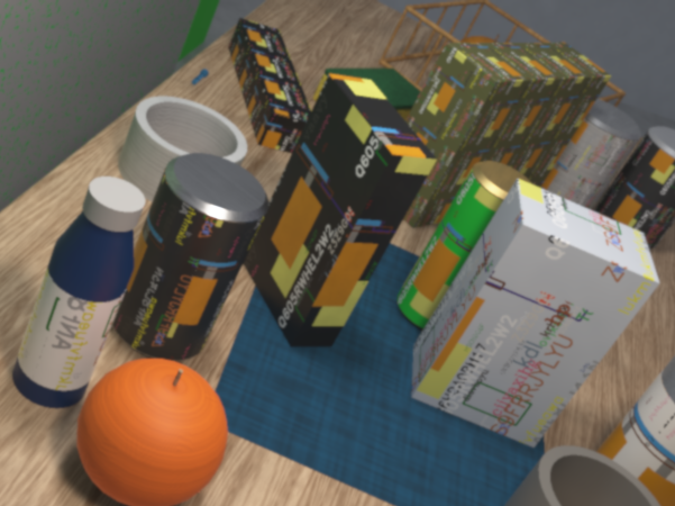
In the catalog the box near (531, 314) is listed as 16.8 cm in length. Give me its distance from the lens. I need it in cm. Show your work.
Real span ~ 16.8 cm (your figure)
Edges: (470, 421), (598, 213)
Span in pixels = sqrt((598 - 470)**2 + (421 - 213)**2) = 244 px
Focal length ~ 1040 px
Distance = focal length * real span / span in pixels = 1040 * 16.8 / 244 = 71.6 cm
